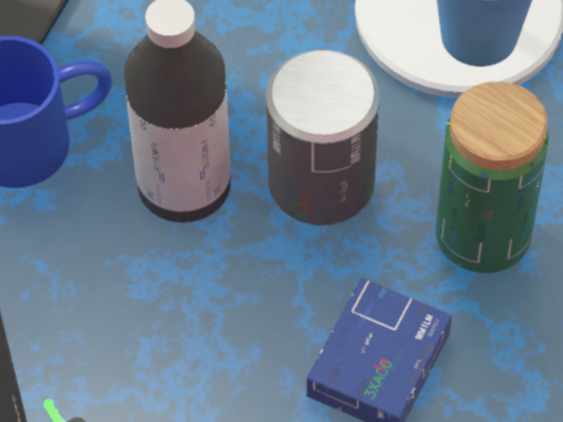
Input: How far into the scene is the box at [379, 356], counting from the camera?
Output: Approximately 1.38m.
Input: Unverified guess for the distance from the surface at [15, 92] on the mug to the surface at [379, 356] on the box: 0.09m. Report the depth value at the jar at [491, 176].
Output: Approximately 1.34m.
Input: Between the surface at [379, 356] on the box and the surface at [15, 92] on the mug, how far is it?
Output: Approximately 0.33m.
